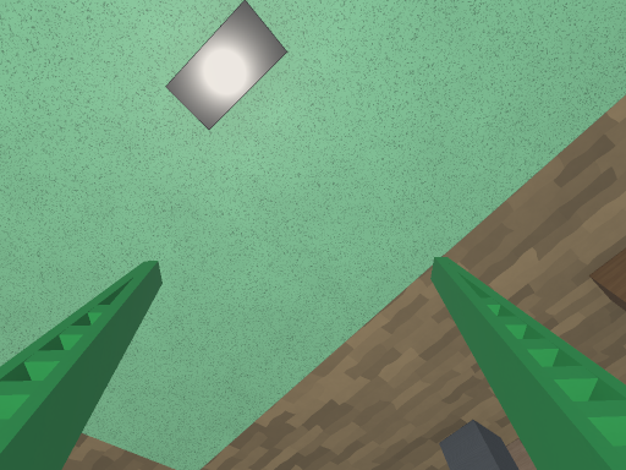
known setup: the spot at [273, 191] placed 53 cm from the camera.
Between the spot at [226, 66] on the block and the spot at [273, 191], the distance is 17.6 cm.
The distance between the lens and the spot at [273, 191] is 53 cm.
